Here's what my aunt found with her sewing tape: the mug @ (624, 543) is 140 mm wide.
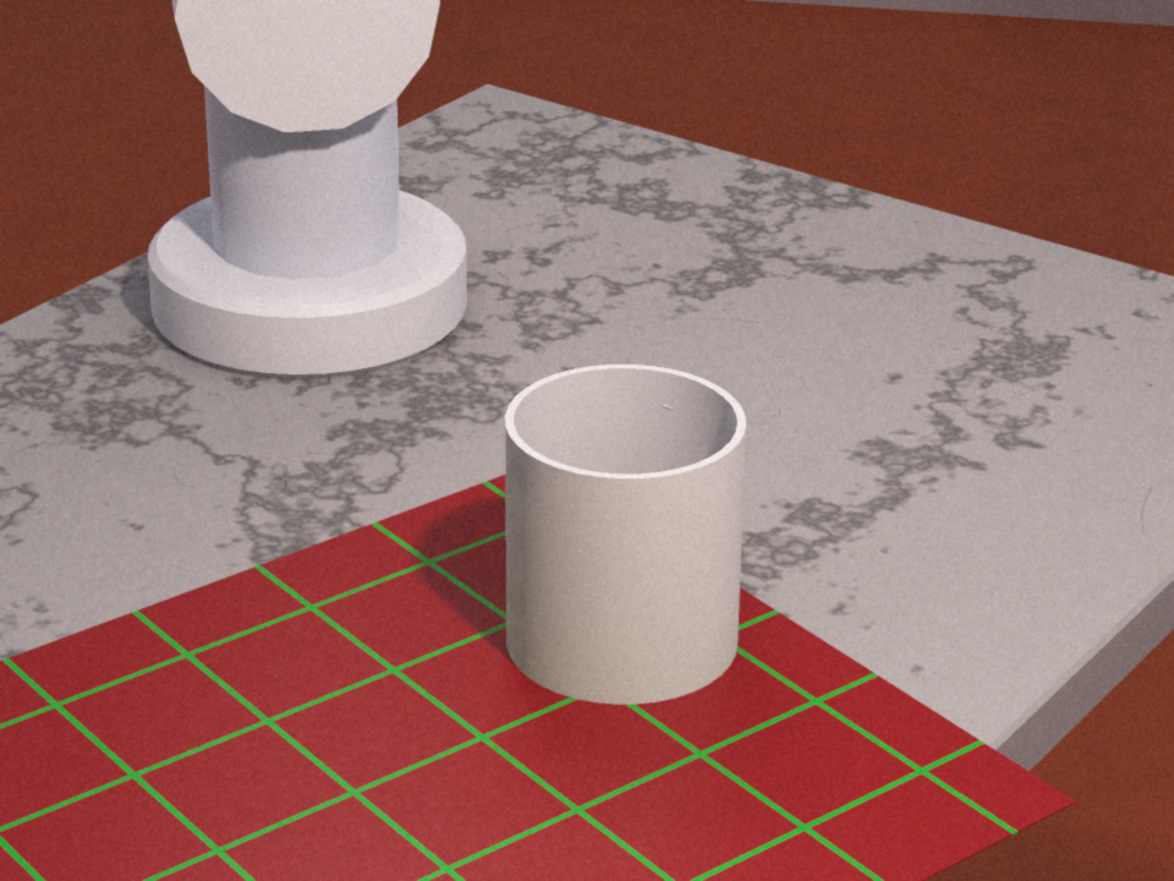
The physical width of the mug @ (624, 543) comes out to 140 mm.
